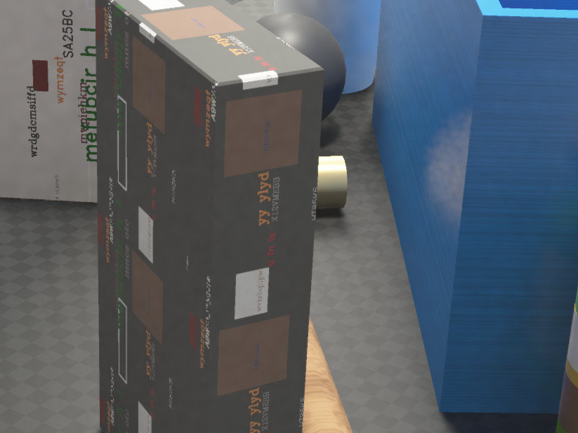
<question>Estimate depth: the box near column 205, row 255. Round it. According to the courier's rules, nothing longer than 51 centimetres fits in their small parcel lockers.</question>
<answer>49 centimetres</answer>
